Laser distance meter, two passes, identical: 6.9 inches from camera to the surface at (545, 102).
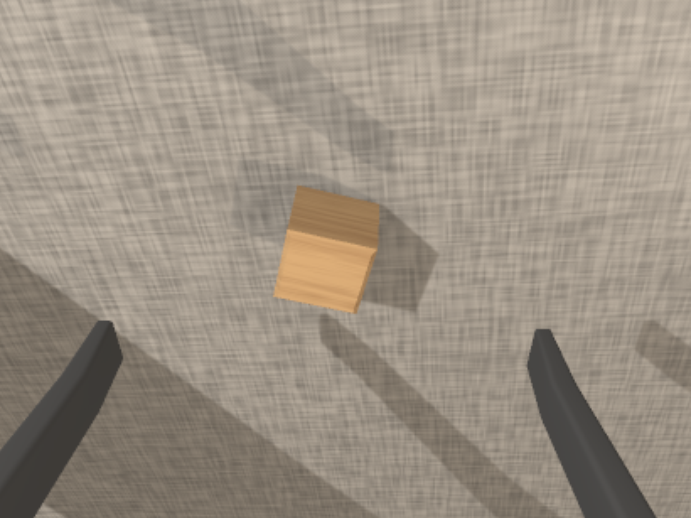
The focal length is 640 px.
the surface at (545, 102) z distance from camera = 6.9 inches
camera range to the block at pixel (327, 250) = 7.1 inches
